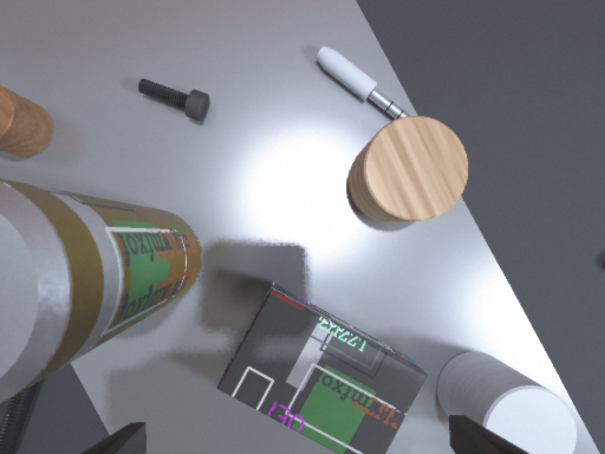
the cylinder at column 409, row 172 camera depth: 172 millimetres
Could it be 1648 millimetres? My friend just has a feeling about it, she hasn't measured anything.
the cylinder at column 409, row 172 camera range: 172 millimetres
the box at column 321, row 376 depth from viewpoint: 184 millimetres
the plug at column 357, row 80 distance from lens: 206 millimetres
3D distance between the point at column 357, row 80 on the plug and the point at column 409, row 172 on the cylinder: 67 millimetres
